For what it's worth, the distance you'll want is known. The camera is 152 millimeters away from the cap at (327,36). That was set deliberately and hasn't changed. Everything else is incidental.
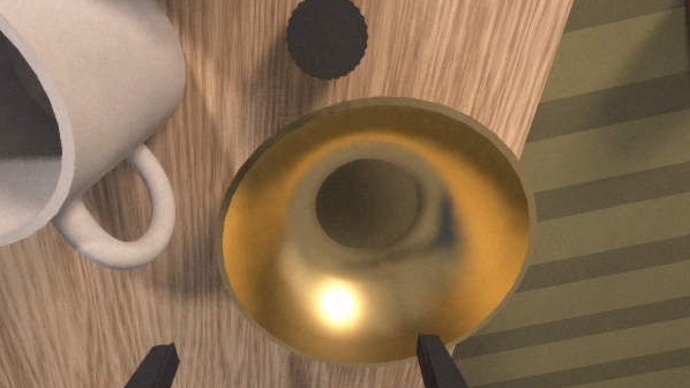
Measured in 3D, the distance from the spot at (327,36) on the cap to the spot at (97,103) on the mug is 83 millimeters.
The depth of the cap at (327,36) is 152 millimeters.
